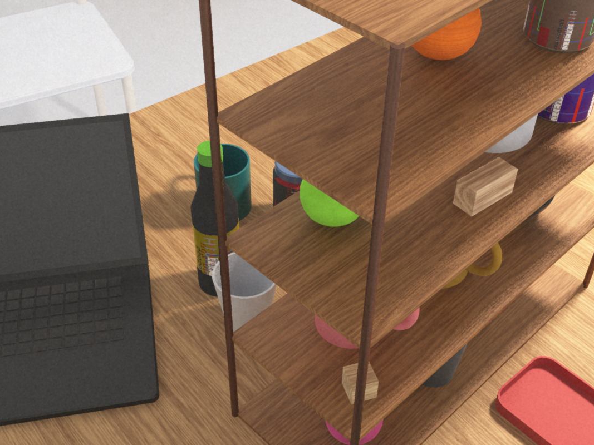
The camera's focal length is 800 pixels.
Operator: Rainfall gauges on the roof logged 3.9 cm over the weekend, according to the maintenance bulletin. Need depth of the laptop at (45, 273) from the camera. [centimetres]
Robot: 109.7 cm
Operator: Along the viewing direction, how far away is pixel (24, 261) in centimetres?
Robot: 108.9 cm
